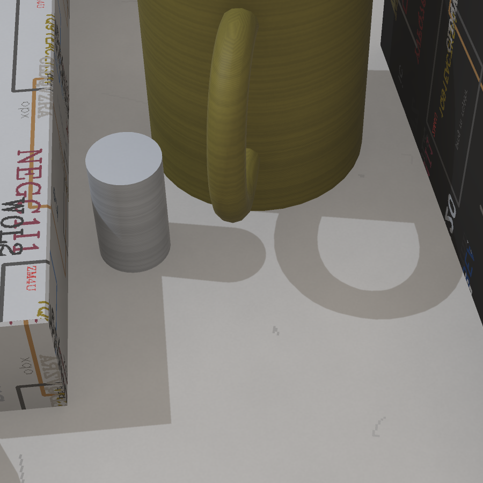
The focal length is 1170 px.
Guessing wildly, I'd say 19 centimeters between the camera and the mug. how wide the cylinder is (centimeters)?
The width of the cylinder is 2.1 centimeters.
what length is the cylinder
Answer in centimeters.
Along its longest axis, the cylinder measures 4.1 centimeters.
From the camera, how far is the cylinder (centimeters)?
In camera coordinates, the cylinder has a depth of 31.8 centimeters.
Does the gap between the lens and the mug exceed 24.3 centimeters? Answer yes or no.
yes
